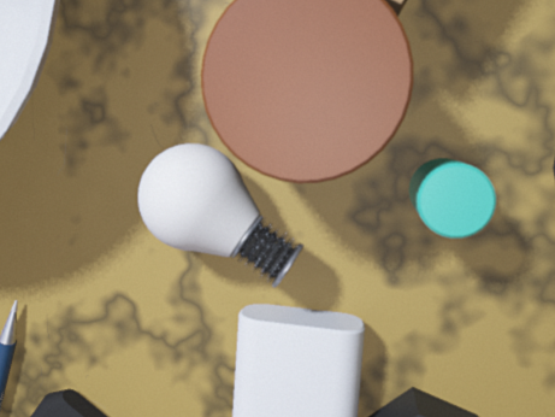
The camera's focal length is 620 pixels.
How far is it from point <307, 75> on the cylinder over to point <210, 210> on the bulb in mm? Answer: 50 millimetres
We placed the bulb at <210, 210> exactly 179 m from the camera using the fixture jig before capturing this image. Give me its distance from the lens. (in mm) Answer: I think there's been a mix-up: it looks like 179 millimetres, not 179 m.
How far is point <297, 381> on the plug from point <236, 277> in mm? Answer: 40 millimetres
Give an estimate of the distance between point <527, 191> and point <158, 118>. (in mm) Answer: 122 millimetres
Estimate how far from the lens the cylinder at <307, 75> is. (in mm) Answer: 154 millimetres
